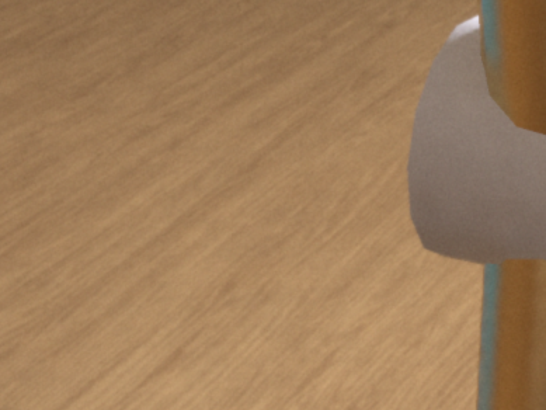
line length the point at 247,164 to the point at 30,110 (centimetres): 38
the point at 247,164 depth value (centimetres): 327
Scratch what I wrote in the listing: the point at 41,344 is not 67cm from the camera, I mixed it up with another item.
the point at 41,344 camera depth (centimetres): 267
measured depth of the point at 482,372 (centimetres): 70
